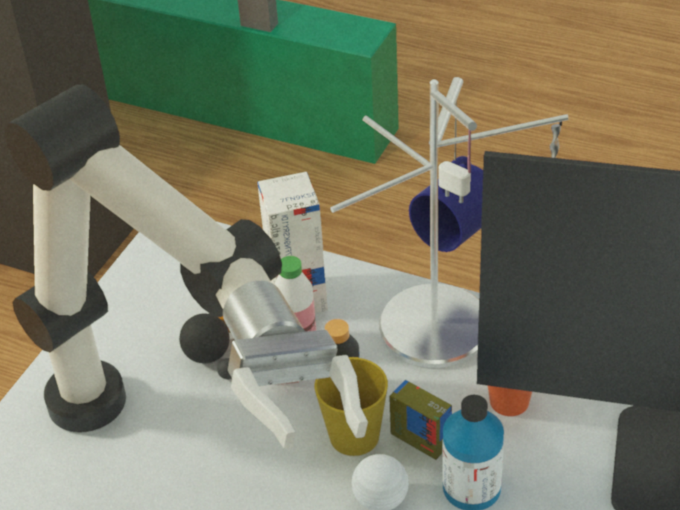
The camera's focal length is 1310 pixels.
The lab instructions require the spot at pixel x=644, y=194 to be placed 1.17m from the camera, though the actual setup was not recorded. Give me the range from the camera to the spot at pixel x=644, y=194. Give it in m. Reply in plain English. In camera coordinates, the spot at pixel x=644, y=194 has a depth of 1.3m.
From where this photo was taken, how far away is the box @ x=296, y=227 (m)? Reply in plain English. The box @ x=296, y=227 has a depth from the camera of 1.68m.
